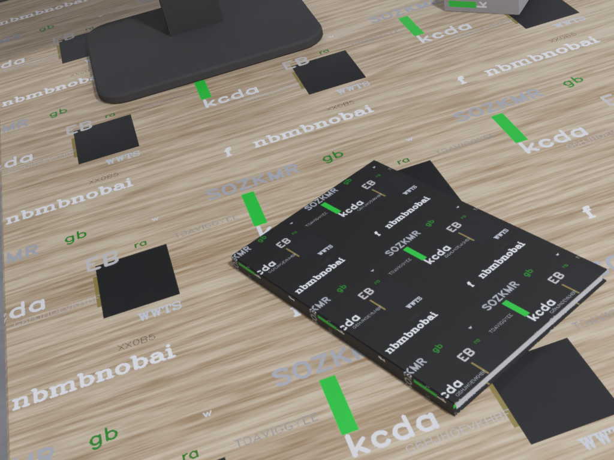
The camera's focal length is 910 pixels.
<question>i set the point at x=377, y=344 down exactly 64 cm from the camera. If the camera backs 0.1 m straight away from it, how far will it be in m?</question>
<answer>That would be 0.74 m.</answer>
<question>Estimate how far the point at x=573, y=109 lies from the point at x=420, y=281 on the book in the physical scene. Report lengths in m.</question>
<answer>Measured point to point, the point at x=420, y=281 on the book and the point at x=573, y=109 are 0.276 m apart.</answer>
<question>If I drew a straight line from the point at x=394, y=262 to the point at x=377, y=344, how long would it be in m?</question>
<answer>The point at x=394, y=262 and the point at x=377, y=344 are 0.087 m apart.</answer>
